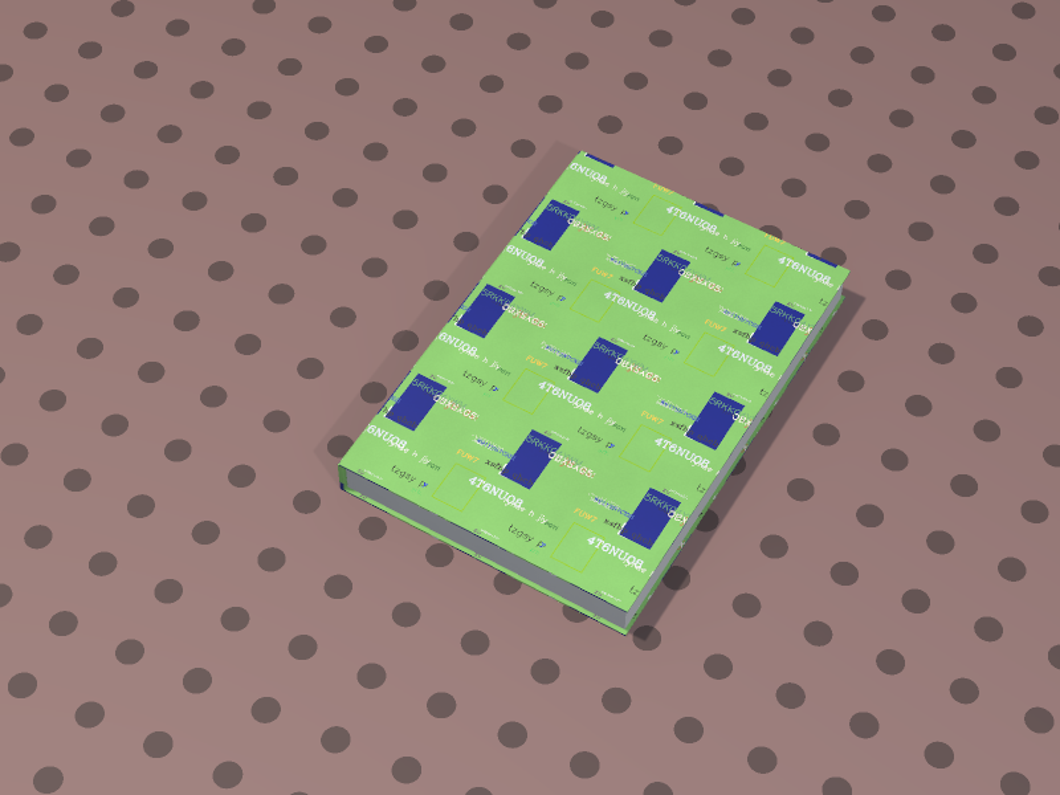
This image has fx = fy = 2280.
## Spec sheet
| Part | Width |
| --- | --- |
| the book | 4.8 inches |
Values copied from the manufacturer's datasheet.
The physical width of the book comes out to 4.8 inches.
